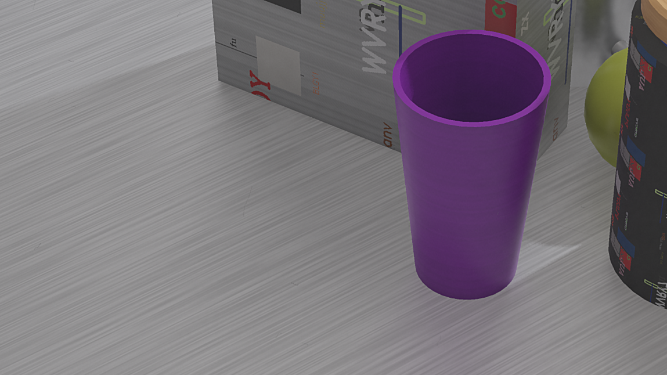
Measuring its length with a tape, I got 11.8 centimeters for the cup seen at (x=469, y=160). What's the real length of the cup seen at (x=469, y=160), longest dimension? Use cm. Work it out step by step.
True size ≈ 11.8 cm, as given
No estimate is needed, so the answer is 11.8 cm.
